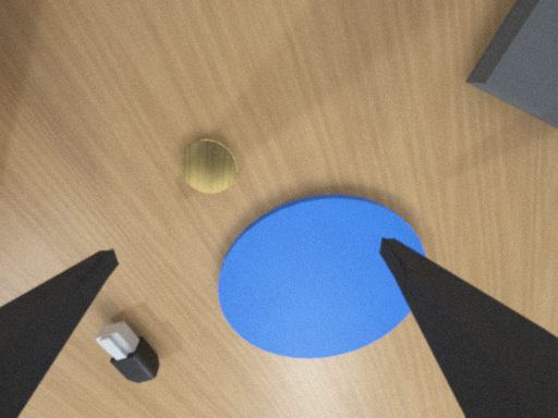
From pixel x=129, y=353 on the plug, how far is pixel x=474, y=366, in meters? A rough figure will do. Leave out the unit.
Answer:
0.14
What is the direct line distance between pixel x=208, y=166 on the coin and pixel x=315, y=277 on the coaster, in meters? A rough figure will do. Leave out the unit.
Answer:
0.07
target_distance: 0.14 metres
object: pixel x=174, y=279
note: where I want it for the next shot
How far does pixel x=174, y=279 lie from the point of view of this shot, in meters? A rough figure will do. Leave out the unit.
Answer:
0.13
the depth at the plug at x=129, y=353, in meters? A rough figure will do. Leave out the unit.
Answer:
0.14
